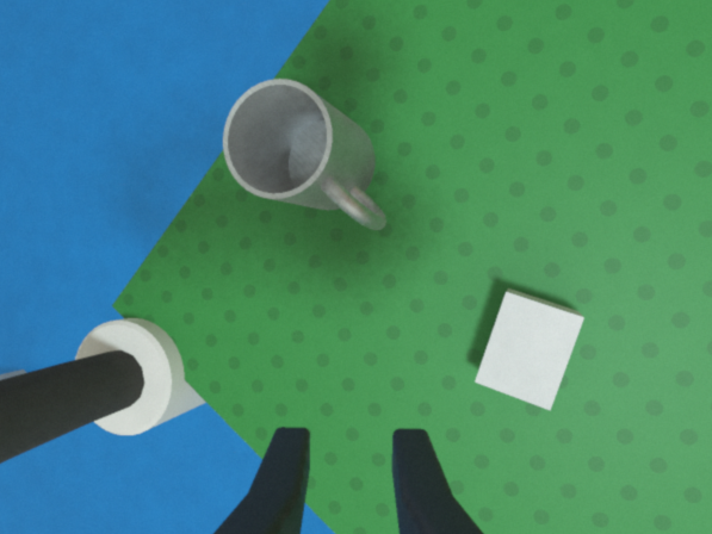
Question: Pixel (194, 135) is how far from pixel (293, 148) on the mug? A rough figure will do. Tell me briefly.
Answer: Going straight from pixel (293, 148) on the mug to pixel (194, 135) covers 37 inches.

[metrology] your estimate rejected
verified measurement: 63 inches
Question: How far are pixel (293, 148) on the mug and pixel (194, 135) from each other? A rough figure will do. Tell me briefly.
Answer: A string stretched from pixel (293, 148) on the mug to pixel (194, 135) would measure 63 inches.

